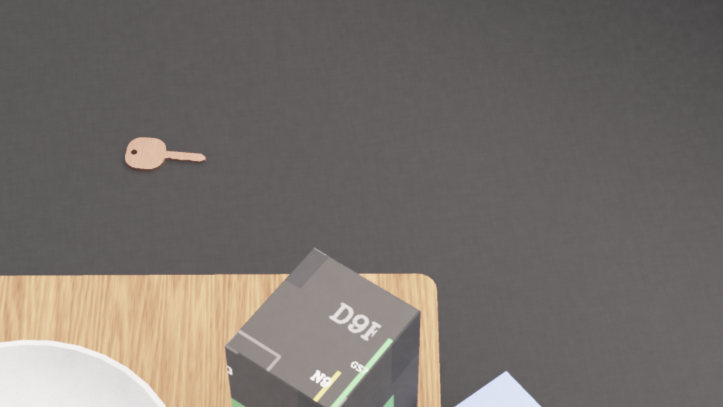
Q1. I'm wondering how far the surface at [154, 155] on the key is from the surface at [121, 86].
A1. 6.3 cm

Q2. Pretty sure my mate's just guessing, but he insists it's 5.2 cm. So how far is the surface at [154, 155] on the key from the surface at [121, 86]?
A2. 6.3 cm

